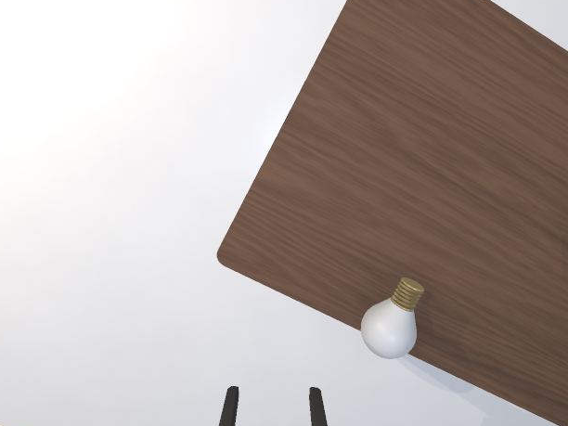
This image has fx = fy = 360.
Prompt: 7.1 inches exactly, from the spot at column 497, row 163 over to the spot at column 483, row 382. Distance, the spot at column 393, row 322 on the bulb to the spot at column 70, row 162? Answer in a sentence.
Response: A string stretched from the spot at column 393, row 322 on the bulb to the spot at column 70, row 162 would measure 9.6 inches.

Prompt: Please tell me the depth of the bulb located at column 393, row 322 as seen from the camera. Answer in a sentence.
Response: The distance between the lens and the bulb located at column 393, row 322 is 9.4 inches.

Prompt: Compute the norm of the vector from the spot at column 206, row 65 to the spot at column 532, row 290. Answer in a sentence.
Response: In the real scene, the spot at column 206, row 65 and the spot at column 532, row 290 are separated by 11.1 inches, point to point.

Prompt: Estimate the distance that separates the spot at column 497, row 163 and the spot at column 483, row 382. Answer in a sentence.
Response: Measured point to point, the spot at column 497, row 163 and the spot at column 483, row 382 are 7.1 inches apart.

